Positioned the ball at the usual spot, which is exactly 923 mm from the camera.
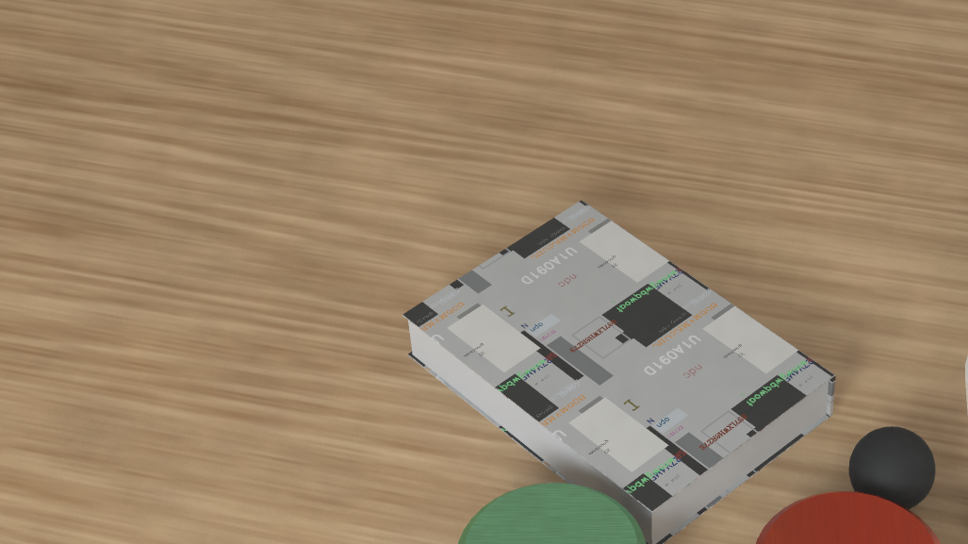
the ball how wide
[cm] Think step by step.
Distance ~ 92.3 cm, as given
Edges: (853, 451), (934, 477)
Size in the image = sqrt((934 - 853)**2 + (477 - 451)**2) = 85 px
Focal length ~ 2070 px
True size = distance * size in the image / focal length = 92.3 * 85 / 2070 = 3.8 cm
